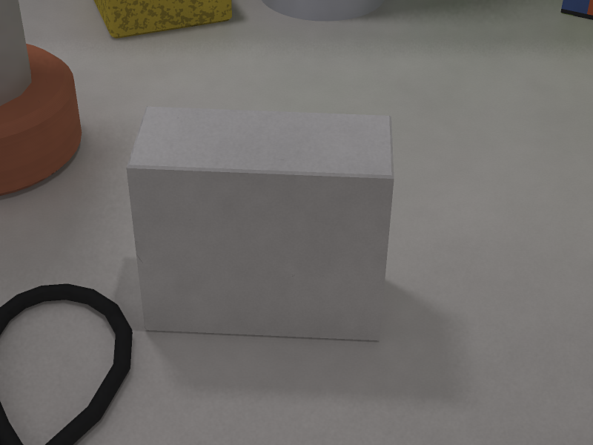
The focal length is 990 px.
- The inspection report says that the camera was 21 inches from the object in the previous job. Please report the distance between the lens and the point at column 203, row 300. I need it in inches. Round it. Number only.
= 14
